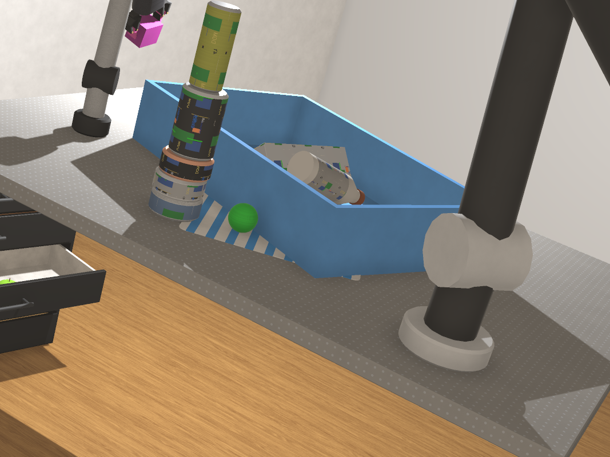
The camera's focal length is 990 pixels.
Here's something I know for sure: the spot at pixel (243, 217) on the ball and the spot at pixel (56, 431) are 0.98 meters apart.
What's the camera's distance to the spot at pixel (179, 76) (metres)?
about 3.66 meters
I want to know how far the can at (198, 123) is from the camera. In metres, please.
about 1.19 meters
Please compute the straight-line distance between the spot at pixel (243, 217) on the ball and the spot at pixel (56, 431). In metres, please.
0.98 meters
